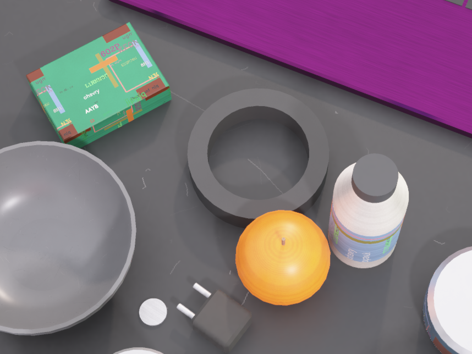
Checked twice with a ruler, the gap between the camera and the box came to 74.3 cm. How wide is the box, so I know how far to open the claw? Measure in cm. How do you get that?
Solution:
Distance from the camera = 74.3 cm (given)
Edge pixels: (46, 115), (152, 58)
Apparent span = sqrt((152 - 46)^2 + (115 - 58)^2) = 120 px
Focal length ≈ 1230 px
True span = distance from the camera * apparent span / focal length = 74.3 * 120 / 1230 = 7.2 cm
